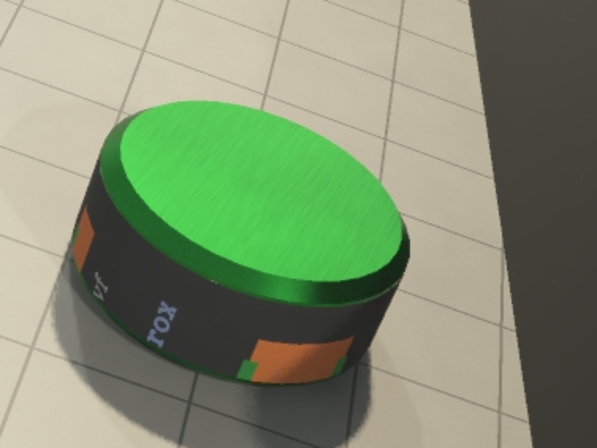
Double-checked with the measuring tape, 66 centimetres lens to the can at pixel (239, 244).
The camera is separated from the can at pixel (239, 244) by 66 centimetres.
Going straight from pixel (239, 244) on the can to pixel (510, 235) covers 19 centimetres.
